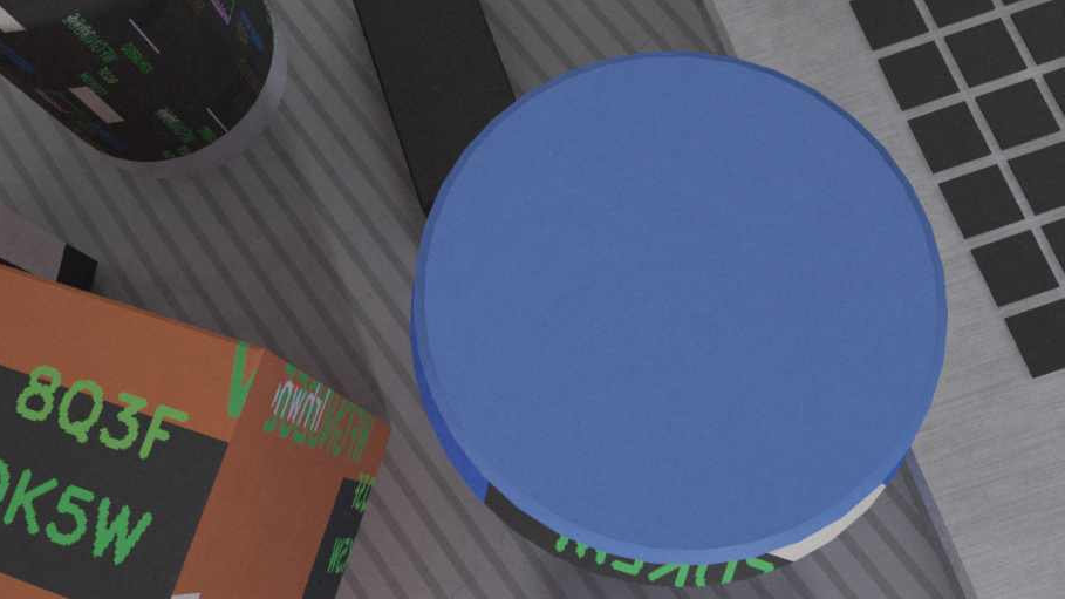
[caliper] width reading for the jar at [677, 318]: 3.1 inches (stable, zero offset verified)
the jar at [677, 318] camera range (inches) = 6.4
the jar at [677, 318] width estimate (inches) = 3.1
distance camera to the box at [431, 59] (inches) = 11.9
